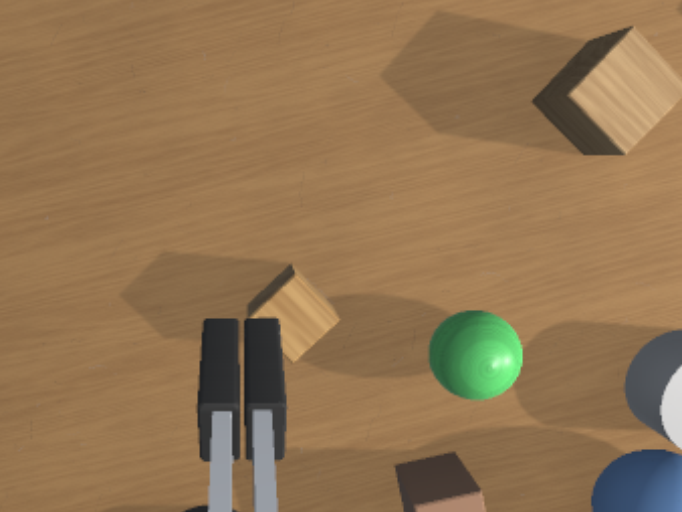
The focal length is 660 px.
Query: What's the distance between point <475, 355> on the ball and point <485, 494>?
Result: 0.096 m
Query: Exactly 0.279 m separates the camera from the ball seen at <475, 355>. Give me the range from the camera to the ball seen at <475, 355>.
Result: 0.279 m
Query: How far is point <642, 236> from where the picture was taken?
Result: 0.322 m
